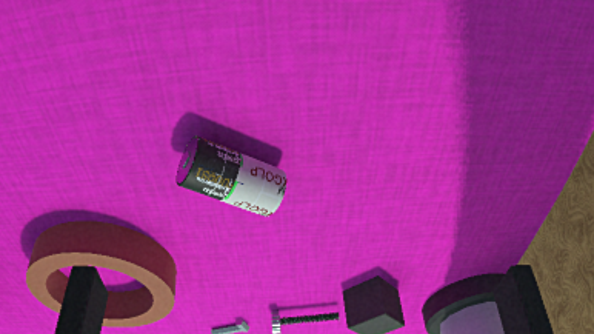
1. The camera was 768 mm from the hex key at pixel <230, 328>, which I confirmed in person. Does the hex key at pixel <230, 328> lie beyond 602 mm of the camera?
Yes
